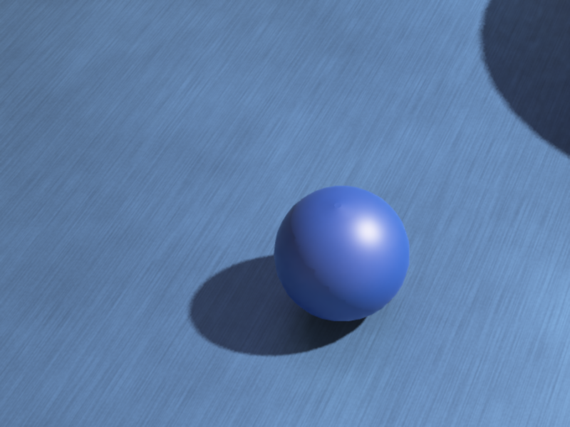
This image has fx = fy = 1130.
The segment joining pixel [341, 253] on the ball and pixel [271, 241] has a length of 57 millimetres.
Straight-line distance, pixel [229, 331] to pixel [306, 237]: 44 millimetres.
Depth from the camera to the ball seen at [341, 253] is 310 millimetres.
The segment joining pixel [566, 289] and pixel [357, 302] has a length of 68 millimetres.
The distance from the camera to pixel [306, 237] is 314 millimetres.
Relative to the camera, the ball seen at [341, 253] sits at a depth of 310 millimetres.
